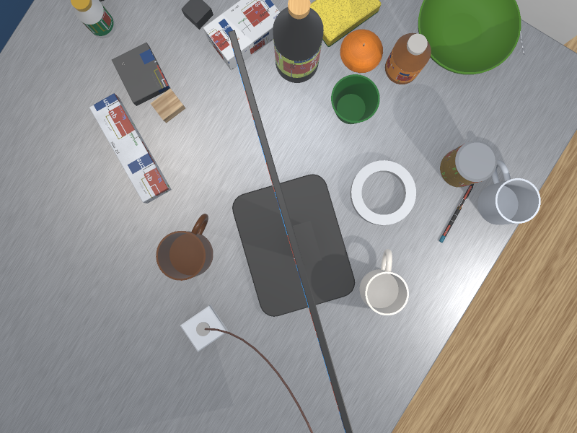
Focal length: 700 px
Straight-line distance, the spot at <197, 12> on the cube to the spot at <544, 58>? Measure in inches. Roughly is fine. Estimated: 24 inches.
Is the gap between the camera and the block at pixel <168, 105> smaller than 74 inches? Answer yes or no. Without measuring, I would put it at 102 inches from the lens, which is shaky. yes
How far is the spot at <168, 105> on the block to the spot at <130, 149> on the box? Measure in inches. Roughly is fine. Close to 4 inches.
